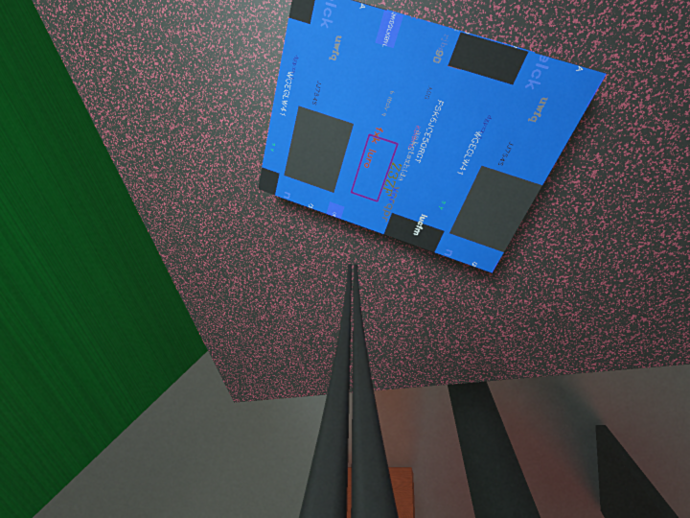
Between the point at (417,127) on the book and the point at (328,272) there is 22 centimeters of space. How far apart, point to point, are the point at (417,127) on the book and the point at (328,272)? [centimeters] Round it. 22
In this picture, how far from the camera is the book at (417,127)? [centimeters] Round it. 28
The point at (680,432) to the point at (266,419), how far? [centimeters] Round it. 236
